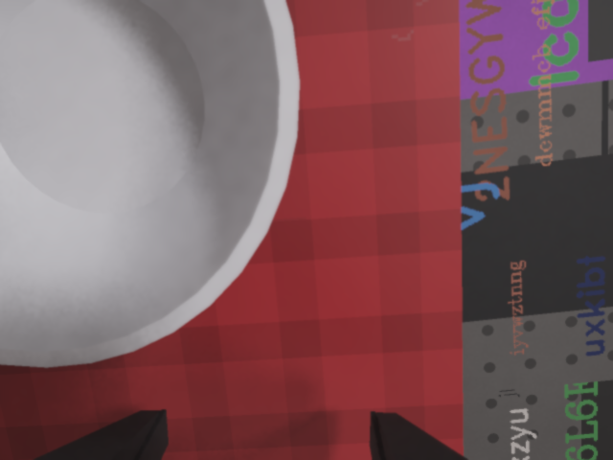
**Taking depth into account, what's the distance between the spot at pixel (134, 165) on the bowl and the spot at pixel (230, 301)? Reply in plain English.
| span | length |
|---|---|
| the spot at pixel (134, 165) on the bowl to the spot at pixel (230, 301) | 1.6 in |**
It's 1.6 in.

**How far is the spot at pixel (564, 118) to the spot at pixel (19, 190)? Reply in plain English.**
I get 5.1 in.

